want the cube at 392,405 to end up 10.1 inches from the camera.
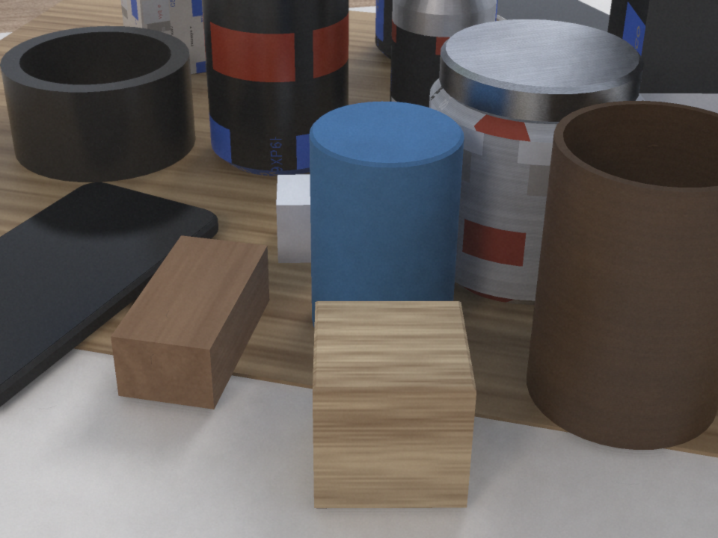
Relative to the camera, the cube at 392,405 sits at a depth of 13.1 inches.
